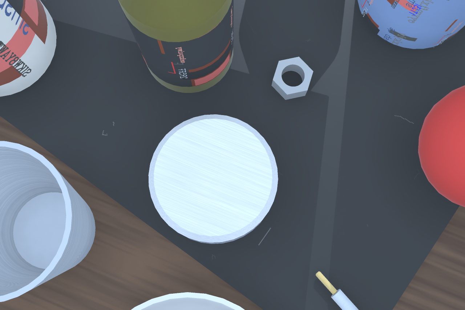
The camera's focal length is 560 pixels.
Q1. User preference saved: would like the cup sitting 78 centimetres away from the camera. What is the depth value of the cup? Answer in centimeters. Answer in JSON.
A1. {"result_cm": 39.2}

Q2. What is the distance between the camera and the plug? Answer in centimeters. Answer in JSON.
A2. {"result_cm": 37.7}

